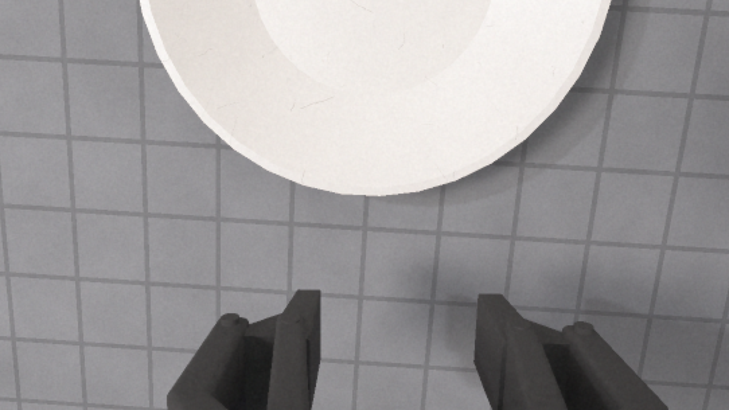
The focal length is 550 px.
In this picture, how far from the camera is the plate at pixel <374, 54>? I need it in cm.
19.7
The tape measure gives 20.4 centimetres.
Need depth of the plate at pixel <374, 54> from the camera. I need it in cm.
20.4
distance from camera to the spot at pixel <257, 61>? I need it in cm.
20.1
